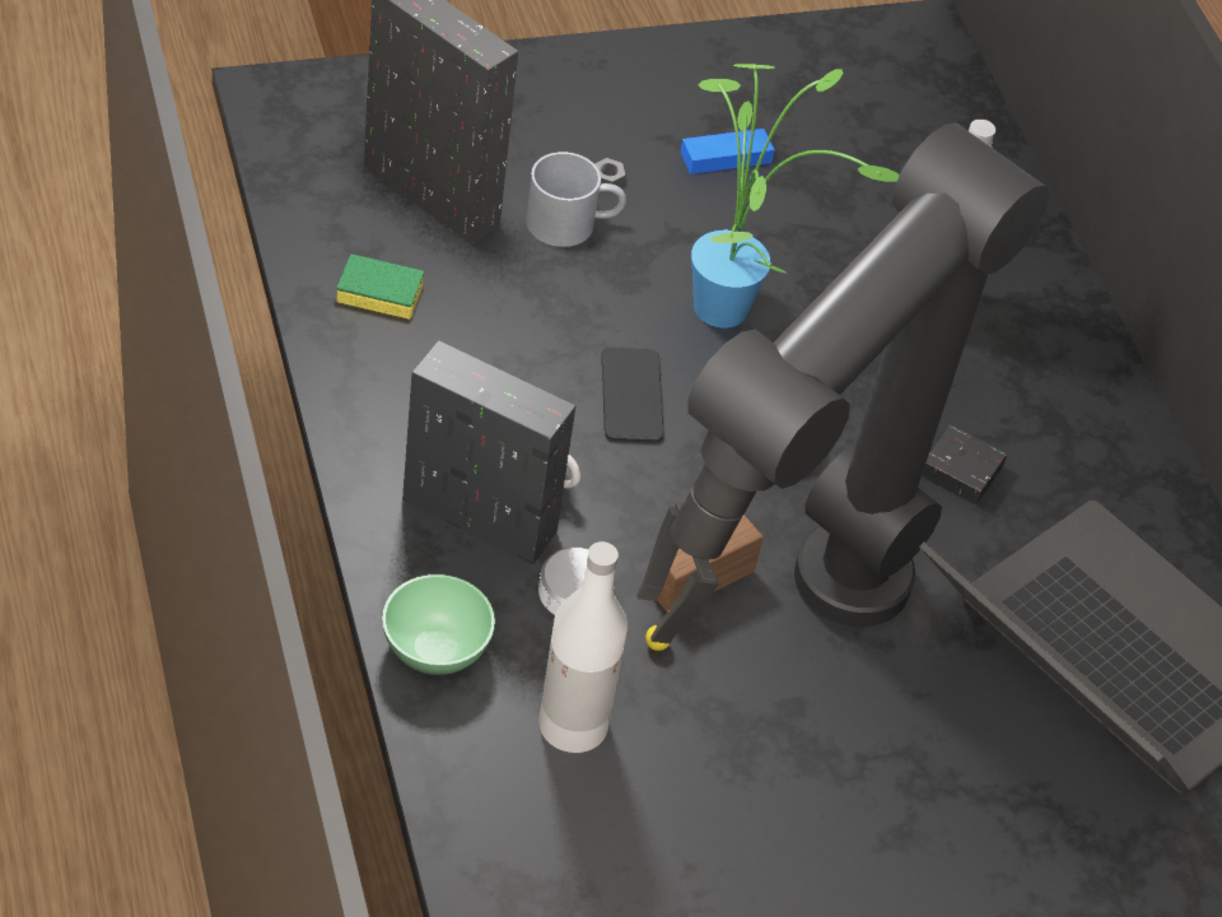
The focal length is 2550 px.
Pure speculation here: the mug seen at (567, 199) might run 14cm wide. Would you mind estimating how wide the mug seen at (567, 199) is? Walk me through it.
Distance ≈ 324.2 cm
Opposite edges: (532, 233), (596, 169)
Size in the image = √((596 - 532)² + (233 - 169)²) = 91 px
Actual size = distance × size in the image / focal length = 324.2 × 91 / 2550 = 11.6 cm
